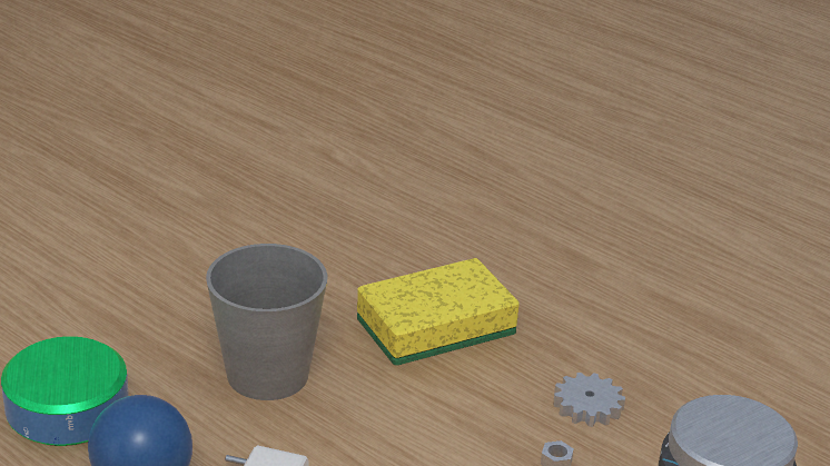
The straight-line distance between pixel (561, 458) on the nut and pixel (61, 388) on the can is 33.4 centimeters.
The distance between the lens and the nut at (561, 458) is 102.7 centimeters.
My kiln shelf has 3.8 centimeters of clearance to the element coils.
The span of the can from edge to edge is 8.3 centimeters.
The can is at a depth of 104.6 centimeters.
